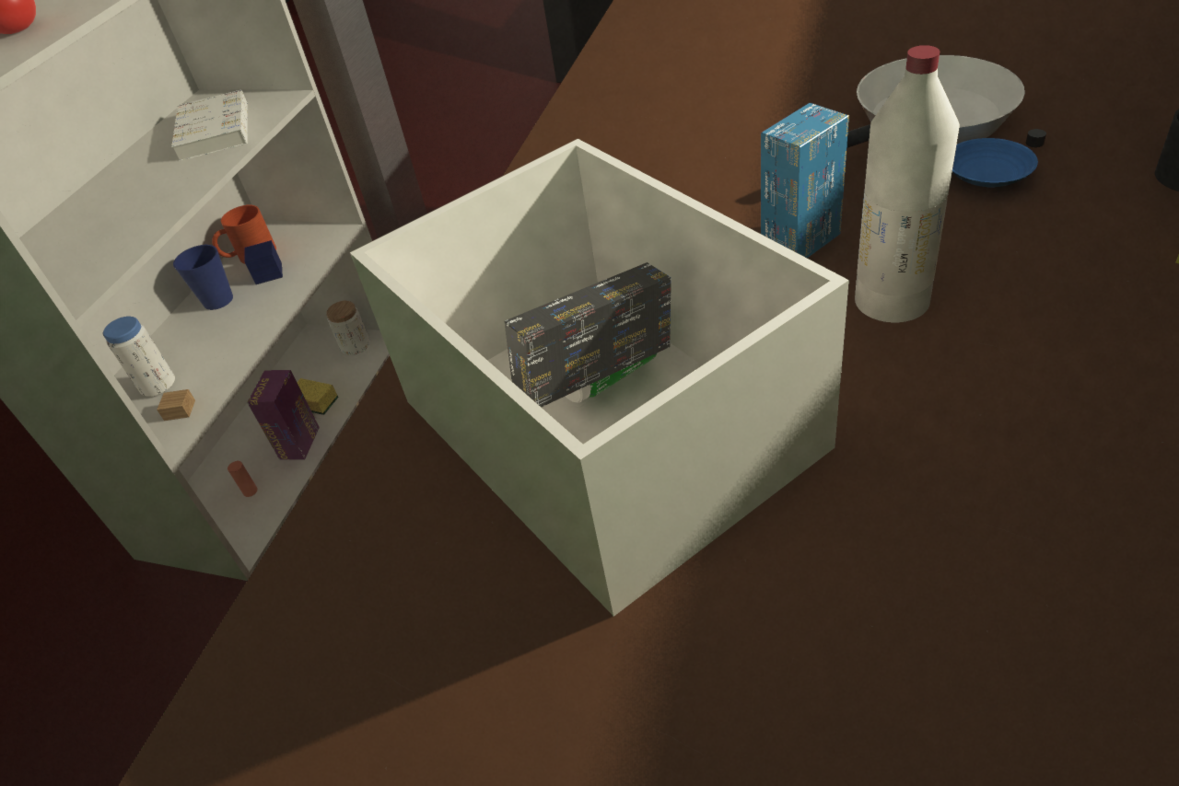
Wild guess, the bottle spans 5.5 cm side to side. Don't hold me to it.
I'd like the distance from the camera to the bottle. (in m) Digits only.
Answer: 0.942
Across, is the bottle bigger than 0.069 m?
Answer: Yes.
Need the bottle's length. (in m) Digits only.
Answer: 0.314
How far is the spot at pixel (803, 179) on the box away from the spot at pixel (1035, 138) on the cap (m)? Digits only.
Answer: 0.442
